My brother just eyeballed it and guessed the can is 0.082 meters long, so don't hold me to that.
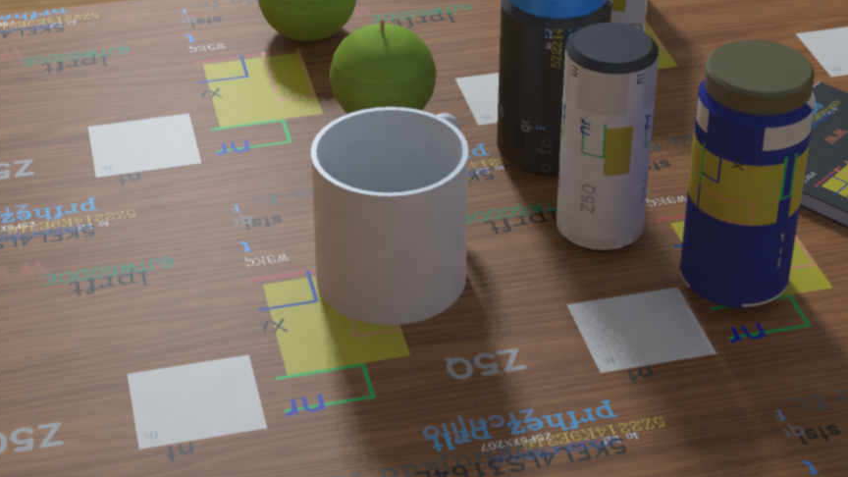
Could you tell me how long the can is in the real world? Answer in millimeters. Around 140 millimeters.
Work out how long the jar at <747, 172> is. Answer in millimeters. Around 156 millimeters.
